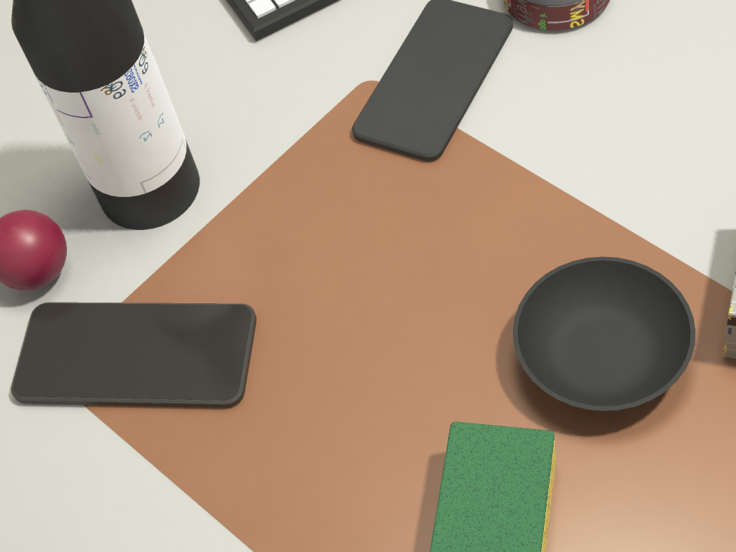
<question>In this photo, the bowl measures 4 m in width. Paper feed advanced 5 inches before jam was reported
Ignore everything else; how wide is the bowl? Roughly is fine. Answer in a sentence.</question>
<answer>It looks closer to 4 inches, so I'd double-check that 4 m.</answer>
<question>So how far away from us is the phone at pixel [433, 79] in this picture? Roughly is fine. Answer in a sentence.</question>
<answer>The phone at pixel [433, 79] sits about 40 inches away.</answer>
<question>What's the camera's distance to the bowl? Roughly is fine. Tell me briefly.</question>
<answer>35 inches.</answer>
